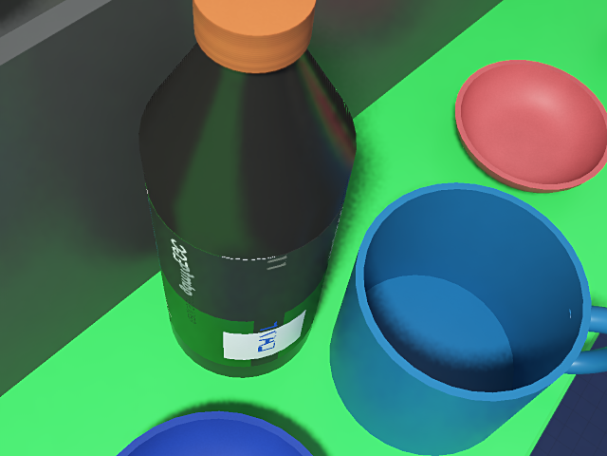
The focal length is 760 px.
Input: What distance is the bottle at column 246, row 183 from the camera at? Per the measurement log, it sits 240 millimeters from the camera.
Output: 240 millimeters
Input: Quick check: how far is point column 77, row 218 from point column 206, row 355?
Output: 96 millimeters
